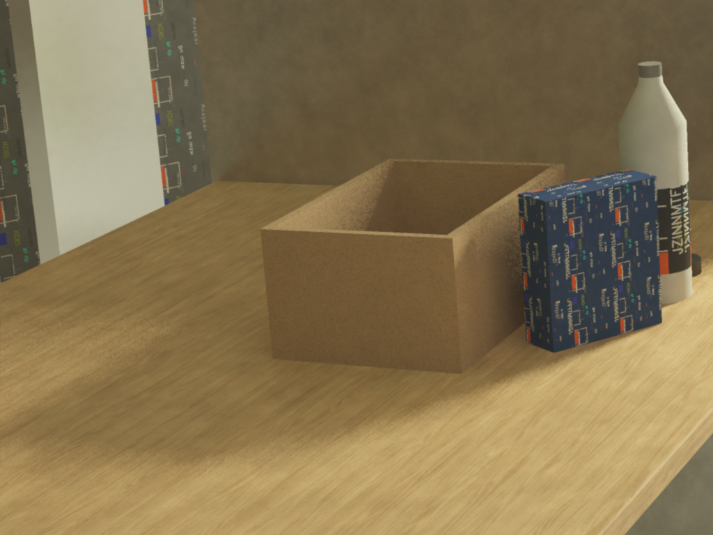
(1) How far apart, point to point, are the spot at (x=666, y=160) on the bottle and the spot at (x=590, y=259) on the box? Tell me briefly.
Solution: Estimated: 0.2 metres.
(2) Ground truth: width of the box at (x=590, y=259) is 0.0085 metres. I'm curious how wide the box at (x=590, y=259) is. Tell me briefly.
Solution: Roughly 0.18 metres. The 0.0085 metres figure must have the wrong number or unit.
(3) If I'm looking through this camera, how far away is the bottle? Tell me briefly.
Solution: Approximately 2.62 metres.
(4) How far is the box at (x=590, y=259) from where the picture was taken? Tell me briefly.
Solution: I'd estimate 2.51 metres.
